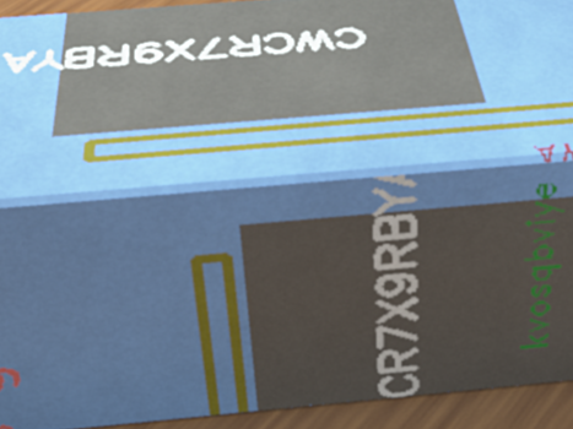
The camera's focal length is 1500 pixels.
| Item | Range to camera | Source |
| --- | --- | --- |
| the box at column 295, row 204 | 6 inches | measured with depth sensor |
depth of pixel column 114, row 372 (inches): 6.5
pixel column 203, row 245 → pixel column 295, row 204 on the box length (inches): 0.4
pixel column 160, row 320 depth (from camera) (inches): 6.3
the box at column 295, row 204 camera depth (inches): 6
